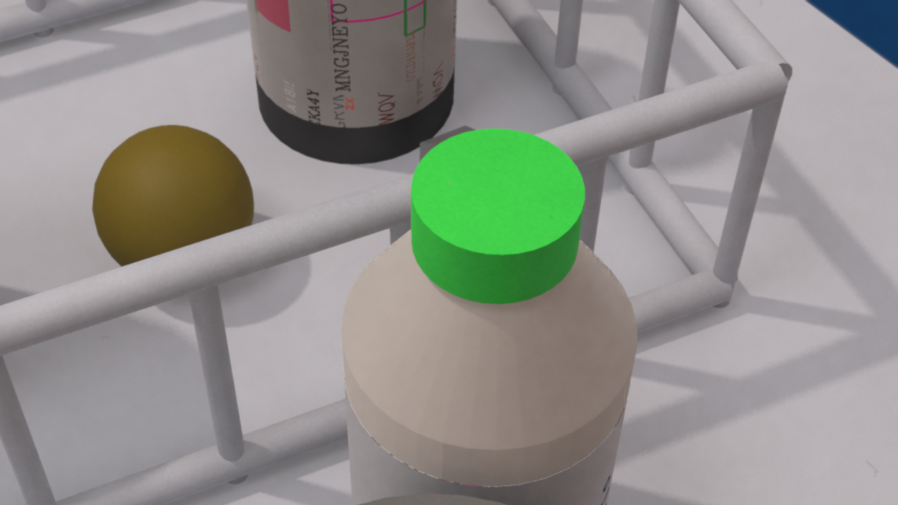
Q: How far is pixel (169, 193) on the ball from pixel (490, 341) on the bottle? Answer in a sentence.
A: Taking depth into account, pixel (169, 193) on the ball and pixel (490, 341) on the bottle are 5.5 inches apart.
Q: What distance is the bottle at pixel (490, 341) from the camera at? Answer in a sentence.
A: Along the camera's viewing axis, the bottle at pixel (490, 341) is 10.2 inches out.
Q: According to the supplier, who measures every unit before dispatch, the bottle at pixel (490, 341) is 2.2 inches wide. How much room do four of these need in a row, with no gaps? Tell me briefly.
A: It works out to 8.8 inches.
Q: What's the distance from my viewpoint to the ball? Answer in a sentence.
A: Along the camera's viewing axis, the ball is 14.6 inches out.
